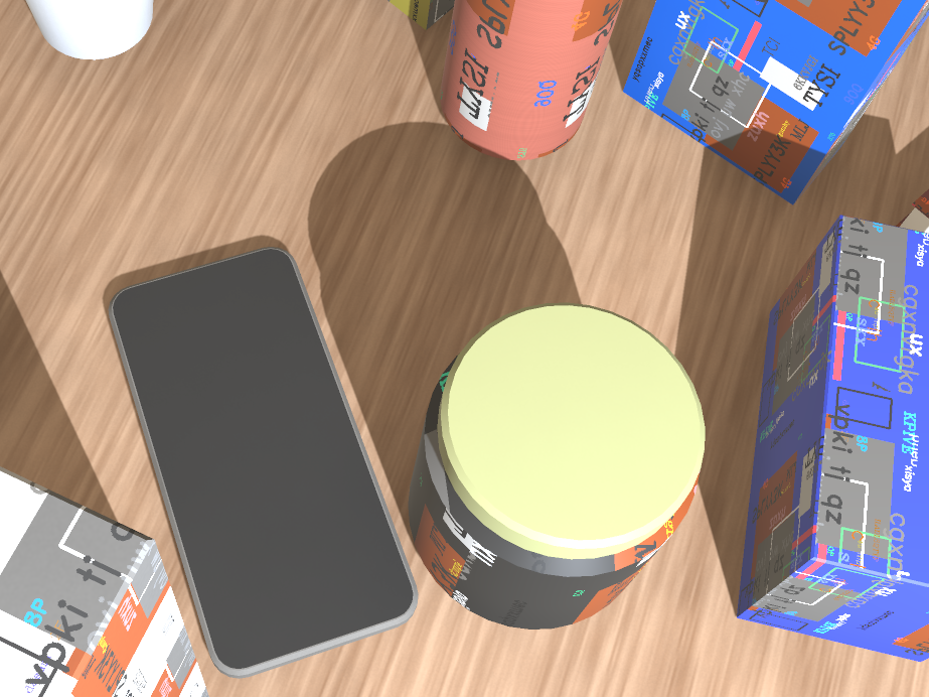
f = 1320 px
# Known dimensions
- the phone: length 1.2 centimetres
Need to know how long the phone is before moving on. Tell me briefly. It looks closer to 15.8 centimetres, so I'd double-check that 1.2 centimetres.
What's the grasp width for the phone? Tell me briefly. About 7.6 centimetres across.
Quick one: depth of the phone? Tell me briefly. Depth: 48.6 centimetres.
